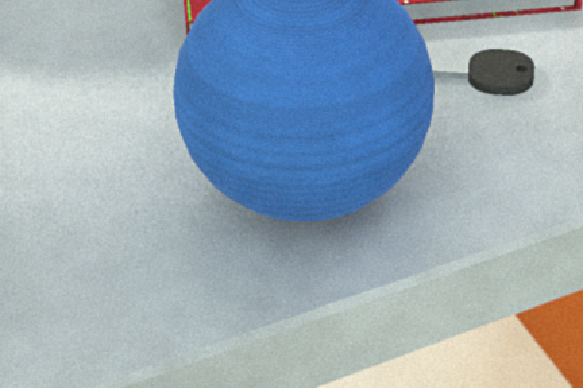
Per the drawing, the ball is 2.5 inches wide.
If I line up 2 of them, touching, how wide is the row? 5 inches
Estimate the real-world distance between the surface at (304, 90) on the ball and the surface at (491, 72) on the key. 4.2 inches
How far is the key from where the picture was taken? 16.5 inches
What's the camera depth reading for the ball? 12.8 inches
